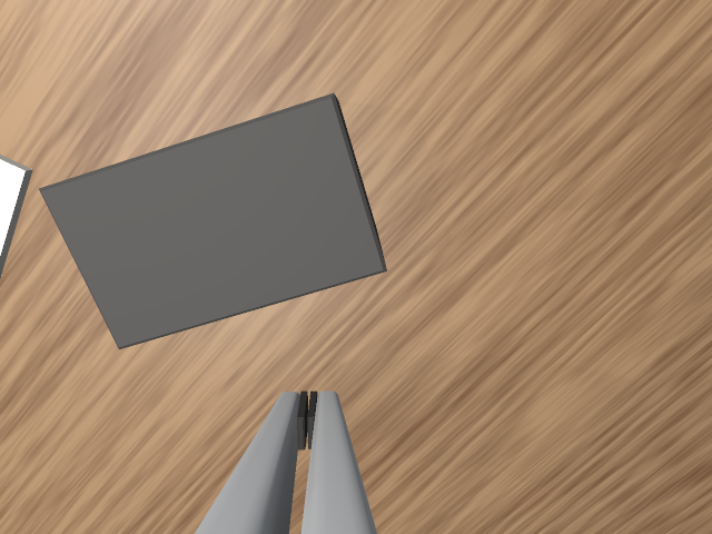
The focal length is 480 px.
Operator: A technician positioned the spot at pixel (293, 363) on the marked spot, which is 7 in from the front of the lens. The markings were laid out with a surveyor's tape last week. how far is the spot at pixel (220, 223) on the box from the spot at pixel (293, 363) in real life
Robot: 3.1 in
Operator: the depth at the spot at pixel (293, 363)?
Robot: 7 in
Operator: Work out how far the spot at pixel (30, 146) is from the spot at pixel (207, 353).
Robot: 3.5 in
